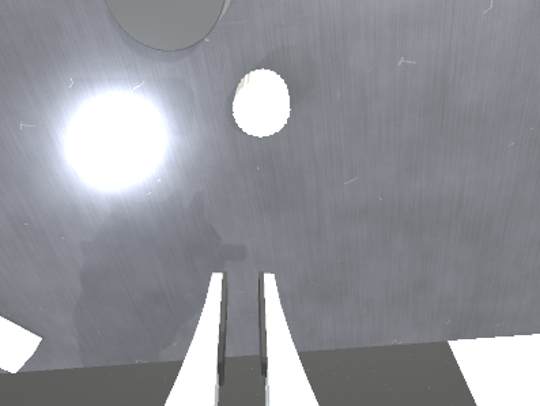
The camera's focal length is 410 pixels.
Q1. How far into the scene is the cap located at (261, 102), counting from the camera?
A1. Approximately 222 mm.

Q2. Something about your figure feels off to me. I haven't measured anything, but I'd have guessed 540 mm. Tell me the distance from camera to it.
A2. Estimated at 222 mm.

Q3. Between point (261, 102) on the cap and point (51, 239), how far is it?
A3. It's about 197 mm.

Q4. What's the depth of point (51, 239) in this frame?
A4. Its depth is about 299 mm.

